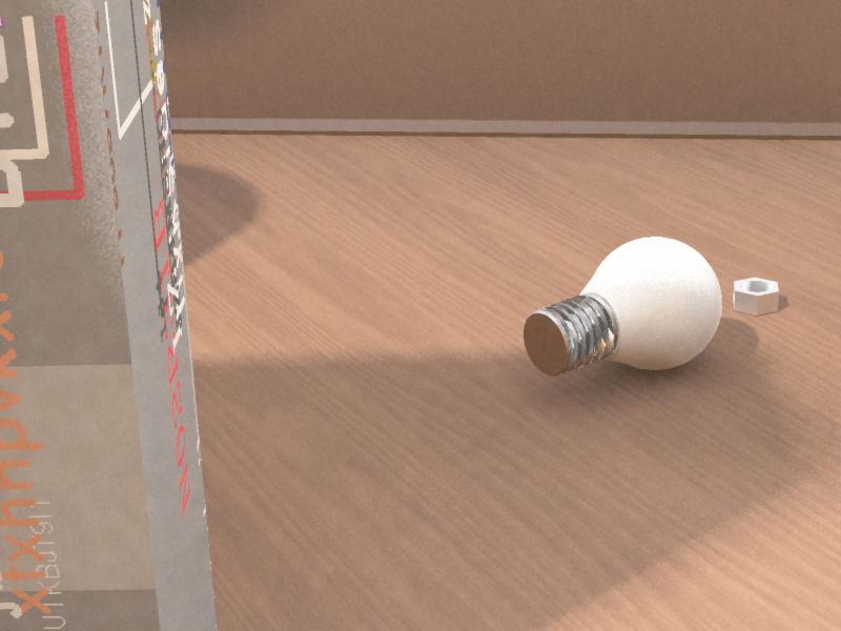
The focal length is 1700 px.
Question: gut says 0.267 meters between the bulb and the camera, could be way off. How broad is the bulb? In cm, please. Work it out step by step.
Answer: Distance ~ 34.7 cm
Endpoints: (618, 249), (625, 363)
Apparent size = sqrt((625 - 618)**2 + (363 - 249)**2) = 114 px
True size = distance * apparent size / focal length = 34.7 * 114 / 1700 = 2.3 cm
